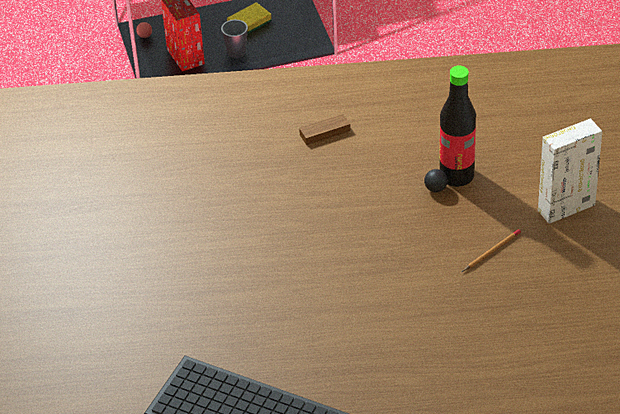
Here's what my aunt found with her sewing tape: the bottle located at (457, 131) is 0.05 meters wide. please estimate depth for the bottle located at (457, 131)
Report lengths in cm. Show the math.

Real span = 5.0 cm (given)
Edge pixels: (440, 125), (474, 126)
Apparent span = √((474 - 440)² + (126 - 125)²) = 34 px
Focal length ≈ 1910 px
Distance from the camera = focal length × real span / apparent span = 1910 × 5.0 / 34 = 280.9 cm
